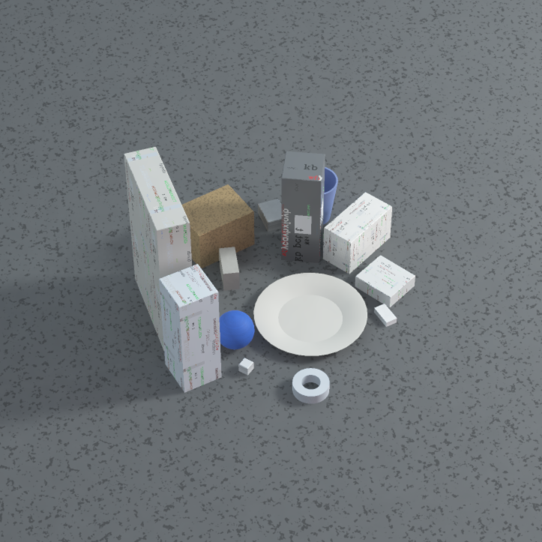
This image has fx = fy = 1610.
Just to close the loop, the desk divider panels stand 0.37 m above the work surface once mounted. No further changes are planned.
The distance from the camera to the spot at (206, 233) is 2.82 m.
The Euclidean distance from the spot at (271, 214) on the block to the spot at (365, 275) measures 0.23 m.
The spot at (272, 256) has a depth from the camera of 2.9 m.
